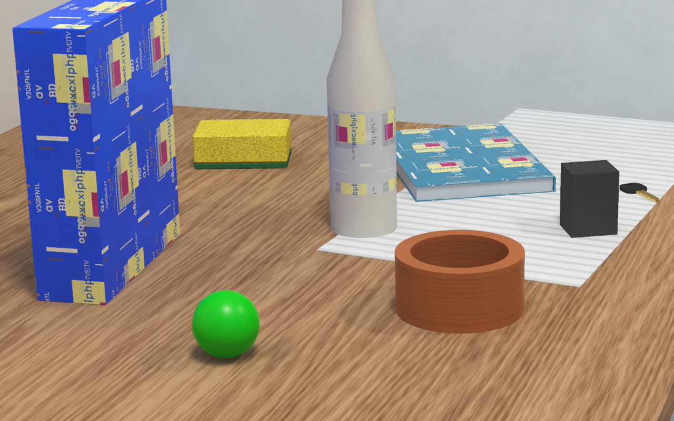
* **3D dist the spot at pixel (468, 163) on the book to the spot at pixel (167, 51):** 34.6 centimeters
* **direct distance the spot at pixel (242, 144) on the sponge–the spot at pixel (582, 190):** 38.9 centimeters
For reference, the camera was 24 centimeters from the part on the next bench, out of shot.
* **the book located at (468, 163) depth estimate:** 154 centimeters
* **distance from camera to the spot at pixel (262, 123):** 162.7 centimeters
